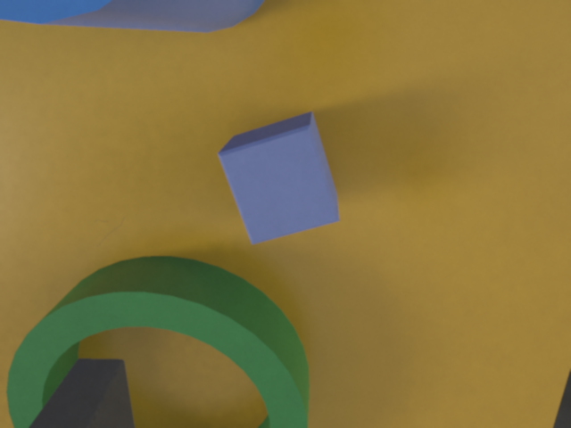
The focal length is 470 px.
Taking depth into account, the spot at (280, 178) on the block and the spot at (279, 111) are 0.028 m apart.
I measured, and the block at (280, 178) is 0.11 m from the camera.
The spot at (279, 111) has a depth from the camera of 0.127 m.
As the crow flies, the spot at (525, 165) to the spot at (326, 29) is 0.065 m.
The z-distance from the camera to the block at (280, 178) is 0.11 m.
